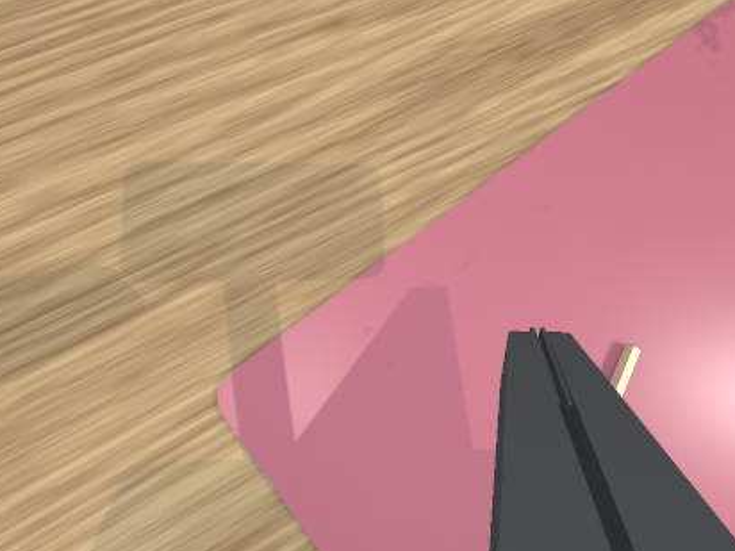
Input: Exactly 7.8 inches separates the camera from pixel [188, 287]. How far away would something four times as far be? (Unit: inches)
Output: Going by the figure you gave, it's 31.2 inches.
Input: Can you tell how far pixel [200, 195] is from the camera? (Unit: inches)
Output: 7.9 inches from the camera.
